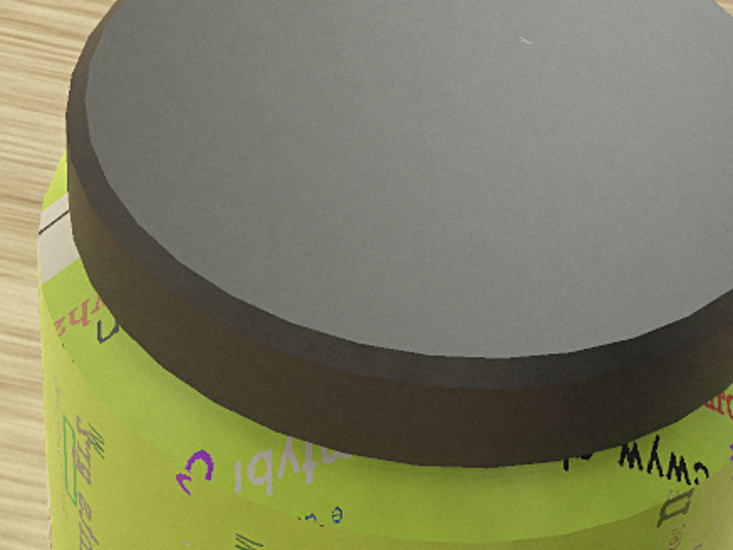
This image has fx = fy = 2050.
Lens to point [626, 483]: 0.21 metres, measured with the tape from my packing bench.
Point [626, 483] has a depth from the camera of 0.21 metres.
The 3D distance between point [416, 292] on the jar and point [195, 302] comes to 0.02 metres.
